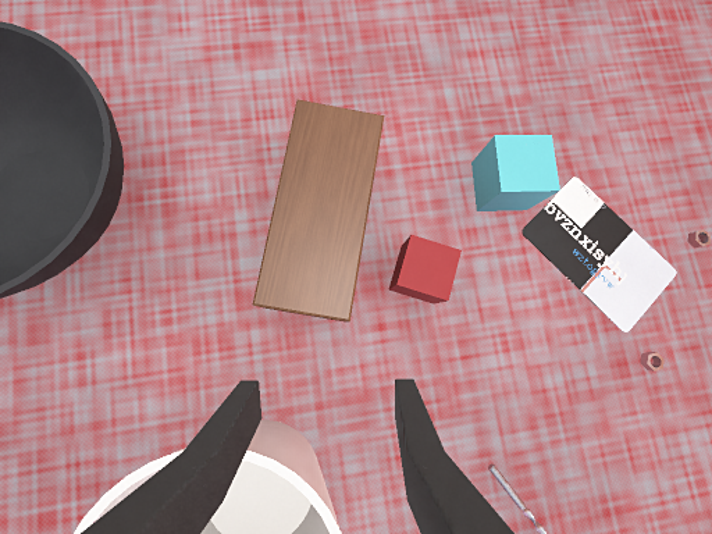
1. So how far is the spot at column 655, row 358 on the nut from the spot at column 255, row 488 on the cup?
Estimated: 23.6 centimetres.
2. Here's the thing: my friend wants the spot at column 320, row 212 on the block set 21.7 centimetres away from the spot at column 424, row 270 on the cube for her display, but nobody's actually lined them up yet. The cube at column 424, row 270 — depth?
Roughly 17.7 centimetres.
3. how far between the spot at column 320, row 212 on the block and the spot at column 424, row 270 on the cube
About 6 centimetres apart.
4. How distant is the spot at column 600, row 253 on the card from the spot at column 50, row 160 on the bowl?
That's roughly 32.9 centimetres.
